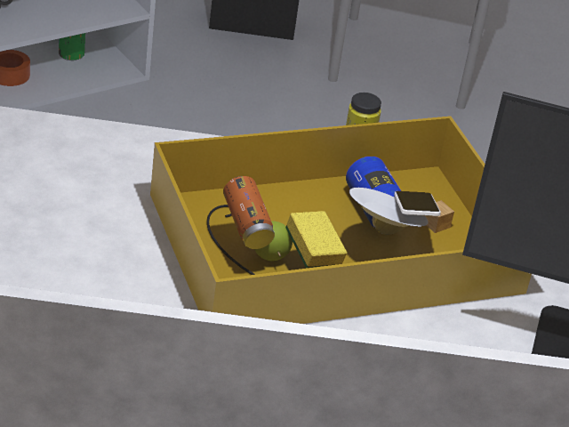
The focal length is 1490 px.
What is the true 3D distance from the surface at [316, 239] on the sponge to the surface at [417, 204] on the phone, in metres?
0.2 m.
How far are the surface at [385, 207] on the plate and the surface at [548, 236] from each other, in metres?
0.35 m.
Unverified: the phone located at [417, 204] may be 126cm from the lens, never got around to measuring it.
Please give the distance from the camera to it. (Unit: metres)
2.67 m.
